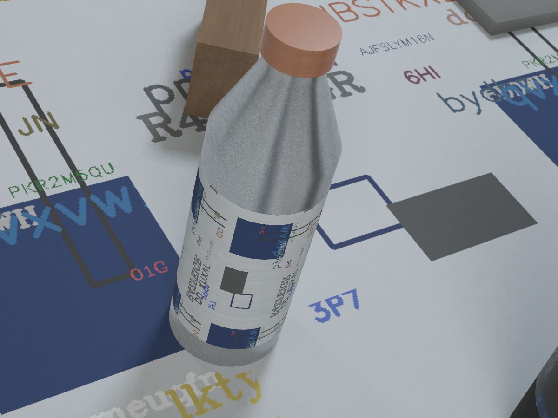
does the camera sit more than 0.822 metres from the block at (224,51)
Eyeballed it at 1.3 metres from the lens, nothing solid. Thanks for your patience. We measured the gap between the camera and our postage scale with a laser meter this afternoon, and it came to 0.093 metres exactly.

nope

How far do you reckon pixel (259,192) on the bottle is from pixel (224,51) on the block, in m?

0.195 metres

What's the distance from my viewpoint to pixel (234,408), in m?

0.475 metres

